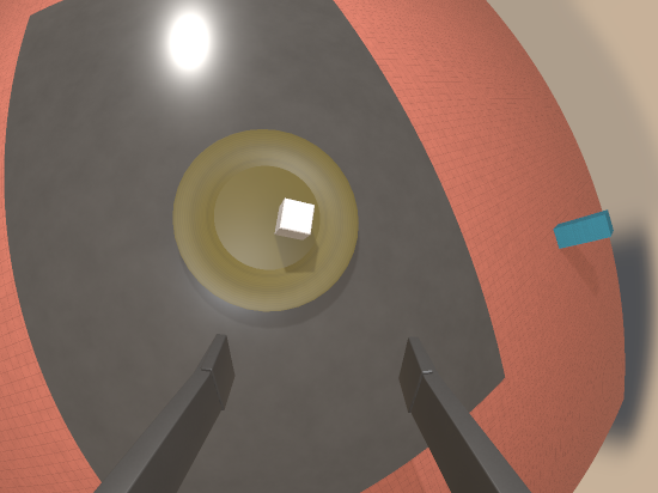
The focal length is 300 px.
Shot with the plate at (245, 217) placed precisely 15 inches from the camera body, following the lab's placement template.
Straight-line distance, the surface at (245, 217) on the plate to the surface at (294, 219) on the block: 2.8 inches.
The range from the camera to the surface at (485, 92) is 83.1 inches.
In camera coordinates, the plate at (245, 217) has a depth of 15 inches.
